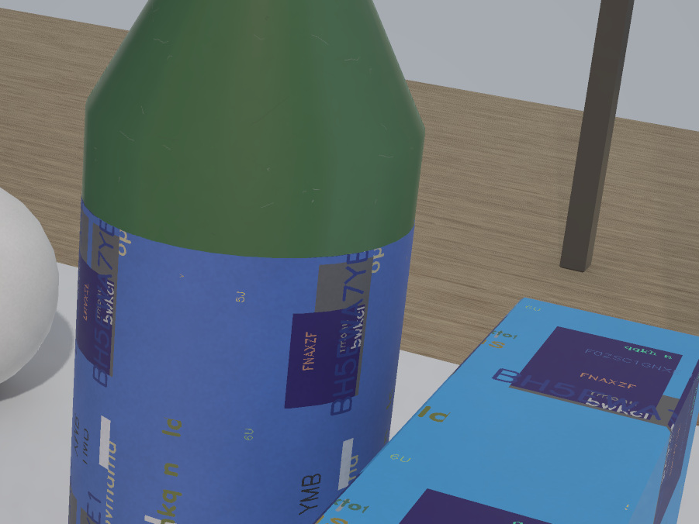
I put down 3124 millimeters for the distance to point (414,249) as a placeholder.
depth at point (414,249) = 3178 millimeters
